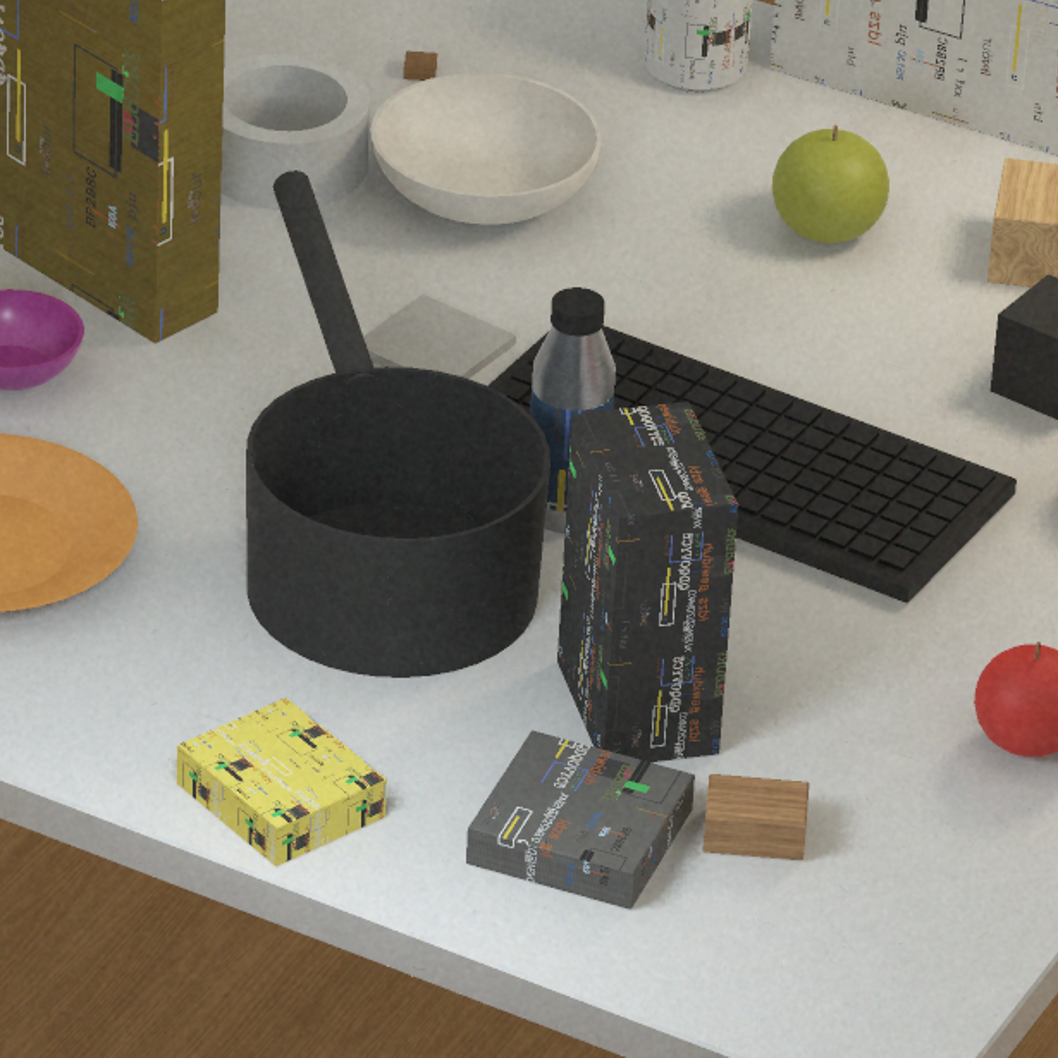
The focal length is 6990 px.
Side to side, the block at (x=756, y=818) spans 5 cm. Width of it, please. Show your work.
Physical size = 5.0 cm (given)
No estimate is needed, so the answer is 5.0 cm.
